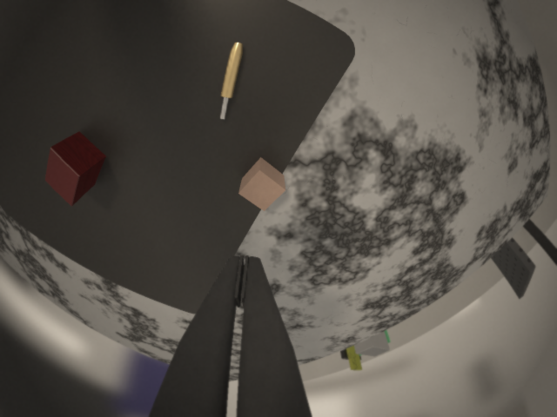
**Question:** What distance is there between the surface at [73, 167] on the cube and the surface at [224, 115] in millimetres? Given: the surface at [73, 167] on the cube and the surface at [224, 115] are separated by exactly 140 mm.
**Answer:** 140

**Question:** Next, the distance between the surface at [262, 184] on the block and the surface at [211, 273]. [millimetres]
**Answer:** 157

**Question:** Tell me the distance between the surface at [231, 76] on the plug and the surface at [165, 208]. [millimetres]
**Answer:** 142

